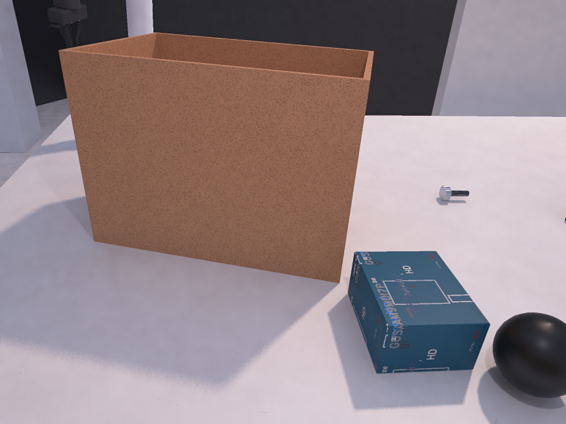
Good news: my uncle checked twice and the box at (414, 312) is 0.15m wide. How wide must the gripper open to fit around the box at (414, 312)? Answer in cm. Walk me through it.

True size = 15.0 cm (given)
There's nothing to calculate: the width is 15.0 cm.
